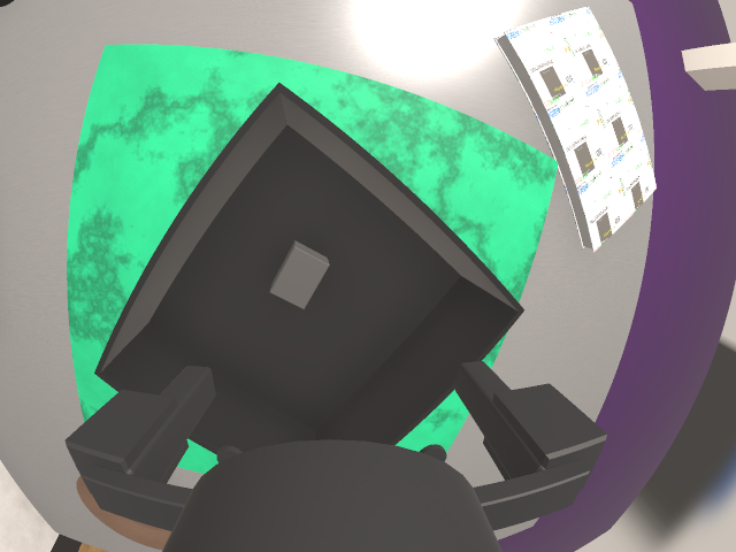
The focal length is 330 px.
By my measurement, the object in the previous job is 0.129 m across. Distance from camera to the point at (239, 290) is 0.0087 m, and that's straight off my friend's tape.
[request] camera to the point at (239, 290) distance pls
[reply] It looks closer to 0.211 m, so I'd double-check that 0.0087 m.
